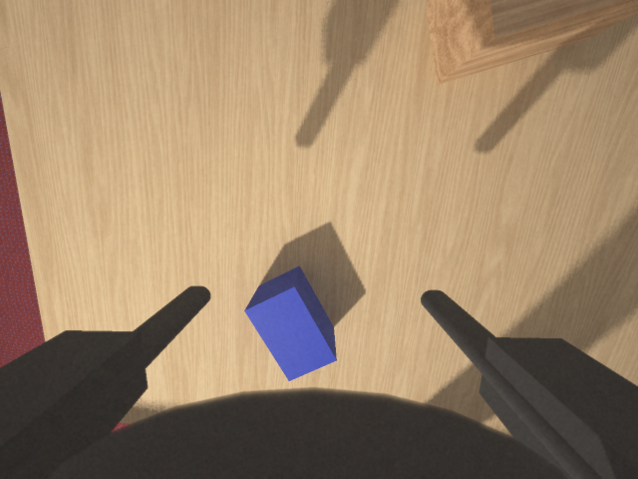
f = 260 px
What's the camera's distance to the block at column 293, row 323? about 18.4cm
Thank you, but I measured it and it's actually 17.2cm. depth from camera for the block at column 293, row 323 17.2cm
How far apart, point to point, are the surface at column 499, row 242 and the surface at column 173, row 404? about 31.3cm
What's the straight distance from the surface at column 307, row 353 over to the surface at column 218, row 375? about 10.6cm
